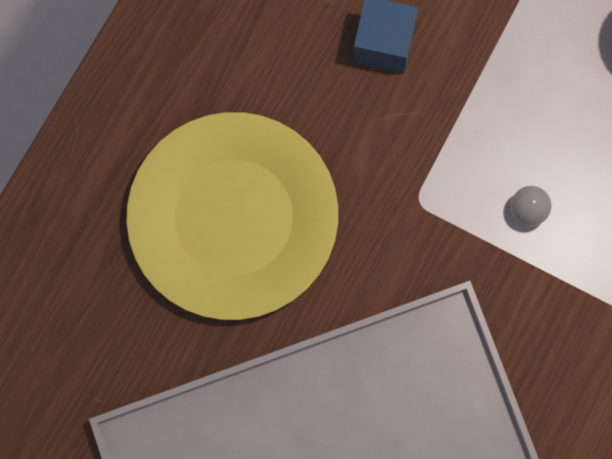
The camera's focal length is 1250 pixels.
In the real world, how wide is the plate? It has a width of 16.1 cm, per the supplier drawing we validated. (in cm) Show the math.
True span ≈ 16.1 cm (your figure)
Answer: 16.1 cm
